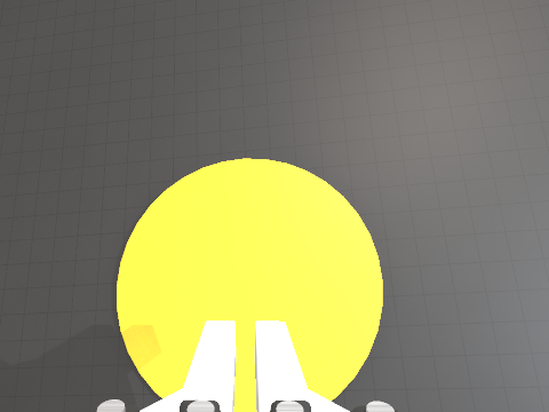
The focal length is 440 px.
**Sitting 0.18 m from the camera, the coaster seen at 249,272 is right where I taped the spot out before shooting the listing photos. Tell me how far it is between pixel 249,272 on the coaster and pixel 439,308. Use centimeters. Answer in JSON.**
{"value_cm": 7.4}

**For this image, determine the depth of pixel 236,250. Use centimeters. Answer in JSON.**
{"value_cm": 18.3}

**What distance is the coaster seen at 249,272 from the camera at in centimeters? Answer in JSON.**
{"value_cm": 18}

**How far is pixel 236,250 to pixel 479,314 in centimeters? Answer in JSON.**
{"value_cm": 9.5}

